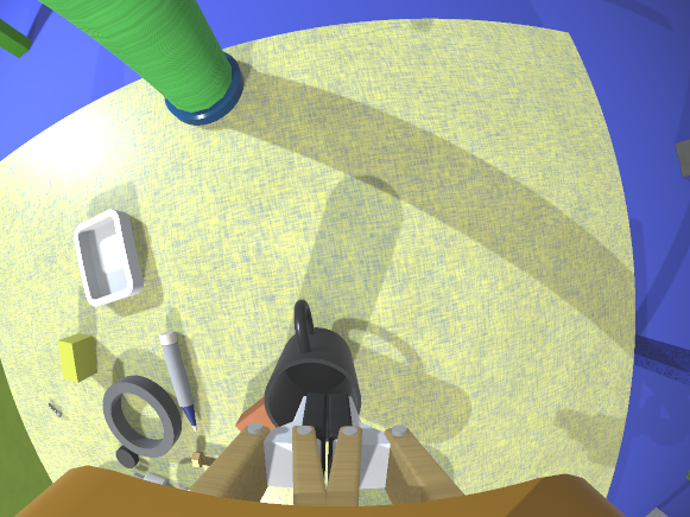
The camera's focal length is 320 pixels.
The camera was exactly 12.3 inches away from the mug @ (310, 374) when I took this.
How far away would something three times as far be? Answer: It works out to 36.9 inches.
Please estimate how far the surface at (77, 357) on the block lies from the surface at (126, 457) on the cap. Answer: It comes to 5.9 inches.
